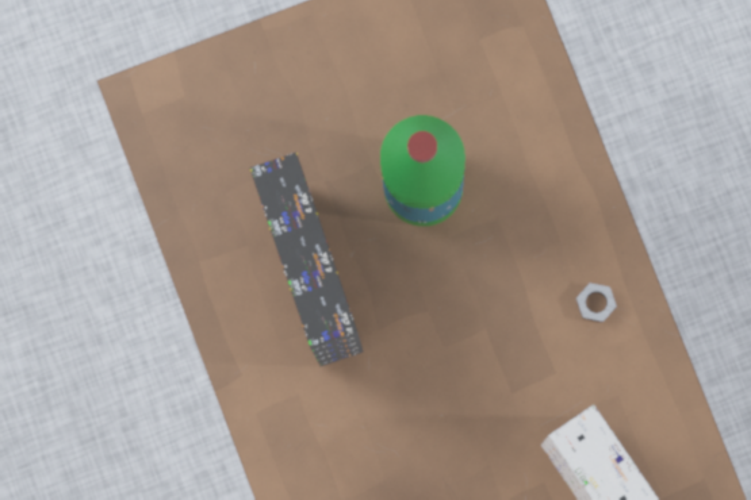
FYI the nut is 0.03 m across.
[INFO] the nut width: 0.03 m
